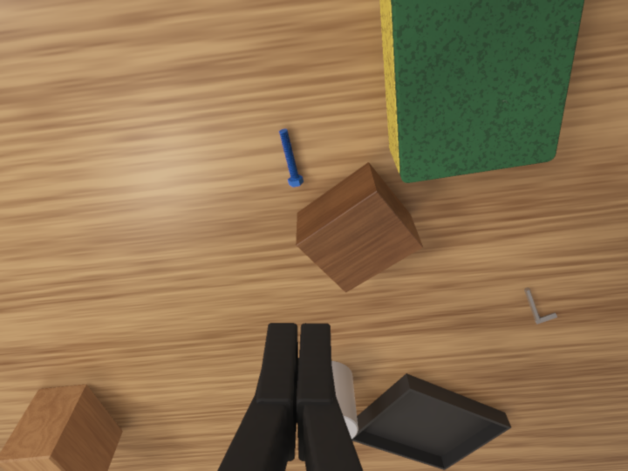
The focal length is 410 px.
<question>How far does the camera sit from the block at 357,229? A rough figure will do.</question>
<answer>9 inches</answer>
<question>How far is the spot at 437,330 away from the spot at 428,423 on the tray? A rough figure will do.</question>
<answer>5 inches</answer>
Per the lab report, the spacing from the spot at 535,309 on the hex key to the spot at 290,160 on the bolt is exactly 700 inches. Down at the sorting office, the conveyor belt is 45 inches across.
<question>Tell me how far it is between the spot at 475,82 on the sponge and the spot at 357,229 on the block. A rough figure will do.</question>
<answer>4 inches</answer>
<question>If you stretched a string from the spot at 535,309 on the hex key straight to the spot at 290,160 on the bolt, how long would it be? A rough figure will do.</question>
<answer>Roughly 8 inches. The 700 inches figure must have the wrong number or unit.</answer>
